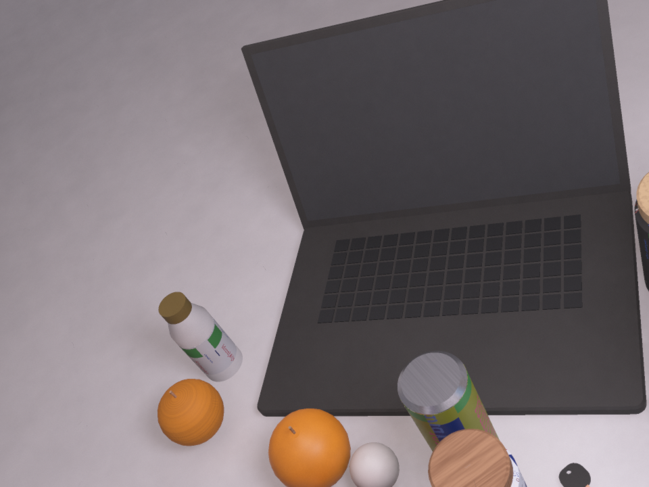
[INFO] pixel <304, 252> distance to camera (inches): 35
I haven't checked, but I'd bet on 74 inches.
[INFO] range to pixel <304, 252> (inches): 35
